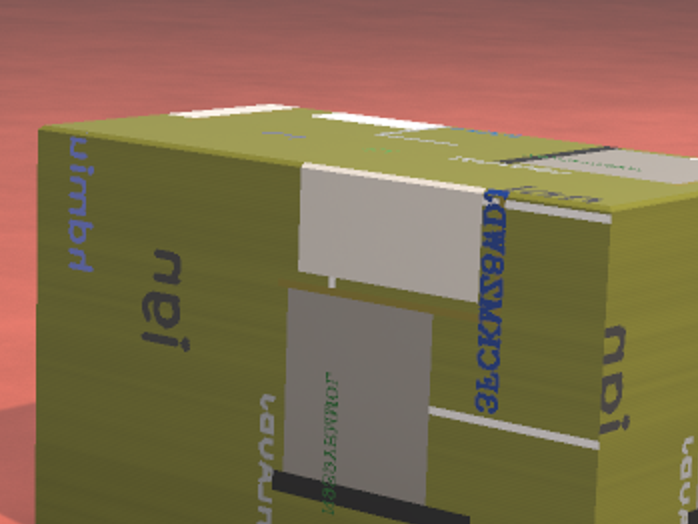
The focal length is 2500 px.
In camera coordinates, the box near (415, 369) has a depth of 41.5 cm.
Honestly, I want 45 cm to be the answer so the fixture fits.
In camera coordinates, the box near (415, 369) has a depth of 41.5 cm.
